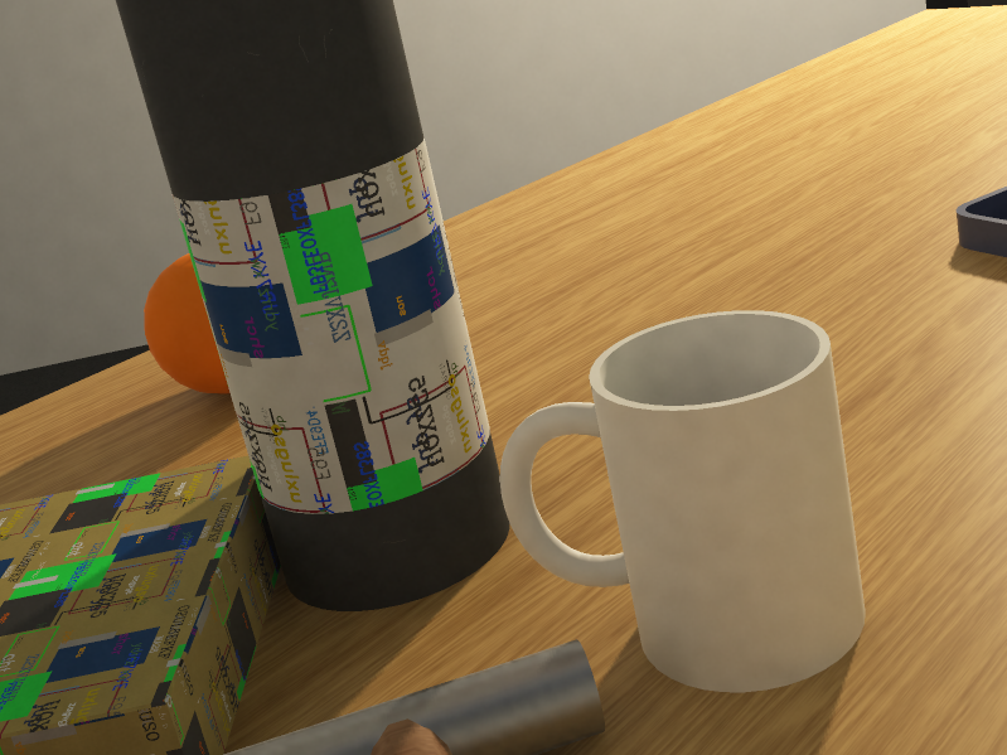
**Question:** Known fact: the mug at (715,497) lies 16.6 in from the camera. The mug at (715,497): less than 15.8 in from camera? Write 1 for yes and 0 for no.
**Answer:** 0

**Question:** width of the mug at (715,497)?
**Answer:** The width of the mug at (715,497) is 4.9 in.

